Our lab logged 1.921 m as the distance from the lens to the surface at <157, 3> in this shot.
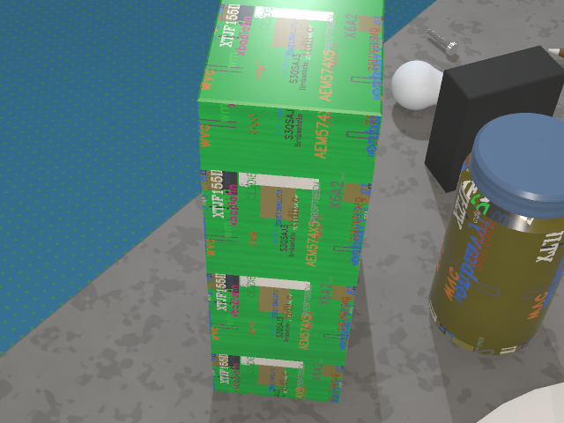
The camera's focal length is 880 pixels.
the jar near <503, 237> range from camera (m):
0.41
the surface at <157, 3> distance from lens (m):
1.921
